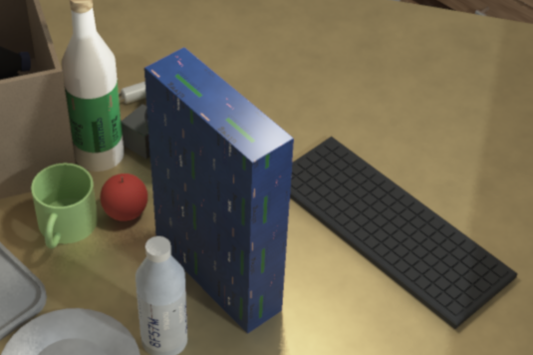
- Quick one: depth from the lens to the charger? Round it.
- 6 ft
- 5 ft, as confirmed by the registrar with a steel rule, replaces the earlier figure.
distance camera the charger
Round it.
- 5 ft
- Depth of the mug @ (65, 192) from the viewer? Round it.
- 5 ft
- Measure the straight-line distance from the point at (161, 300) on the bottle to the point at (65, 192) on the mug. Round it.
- 1 ft
